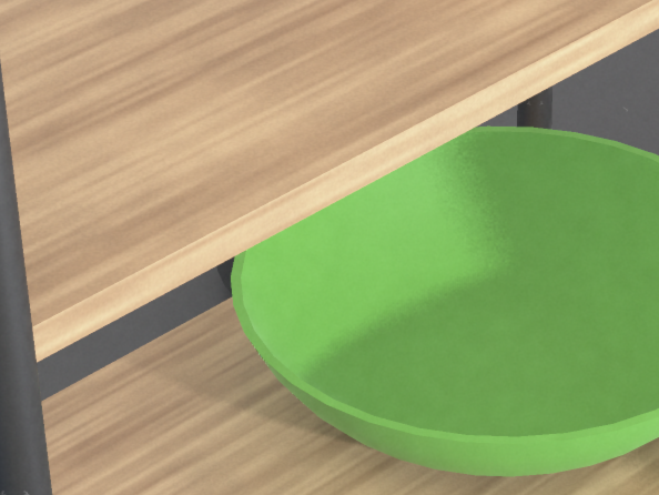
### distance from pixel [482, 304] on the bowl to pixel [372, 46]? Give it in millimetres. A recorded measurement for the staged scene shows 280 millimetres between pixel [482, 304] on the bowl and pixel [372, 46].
280 millimetres

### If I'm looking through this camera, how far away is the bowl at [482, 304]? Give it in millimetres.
896 millimetres

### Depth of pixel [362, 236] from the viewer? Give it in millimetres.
897 millimetres

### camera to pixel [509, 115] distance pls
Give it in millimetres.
1430 millimetres

